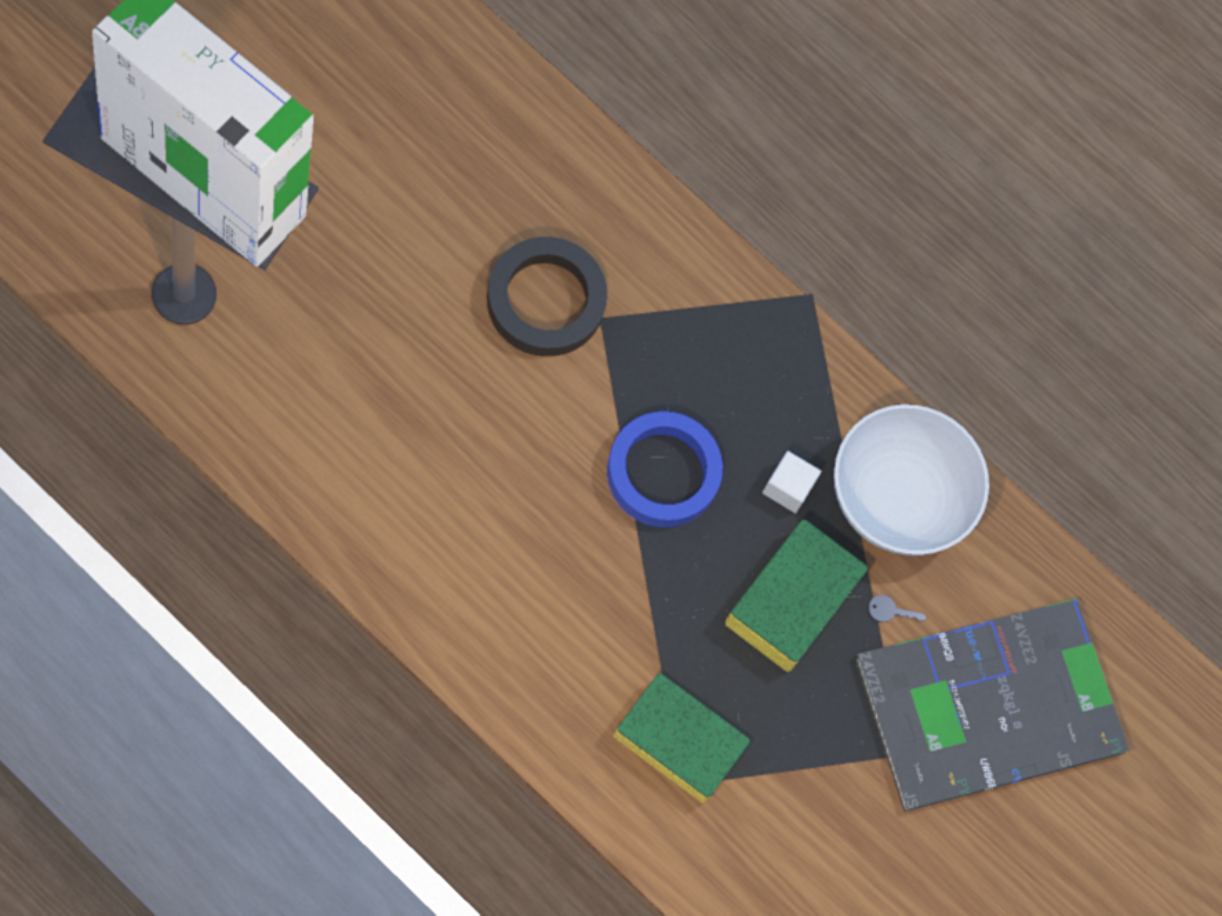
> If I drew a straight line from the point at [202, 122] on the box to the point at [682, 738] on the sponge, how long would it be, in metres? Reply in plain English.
About 0.74 m.
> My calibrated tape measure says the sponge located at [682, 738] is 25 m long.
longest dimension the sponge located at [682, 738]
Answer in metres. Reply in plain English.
About 0.1 m, going by the photo. Is 25 m a typo?
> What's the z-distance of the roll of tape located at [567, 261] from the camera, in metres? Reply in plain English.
Somewhere near 2.79 m.
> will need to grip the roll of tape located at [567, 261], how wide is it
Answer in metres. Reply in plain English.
Around 0.11 m, I'd say.
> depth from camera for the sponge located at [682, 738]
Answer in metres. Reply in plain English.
2.64 m from the camera.
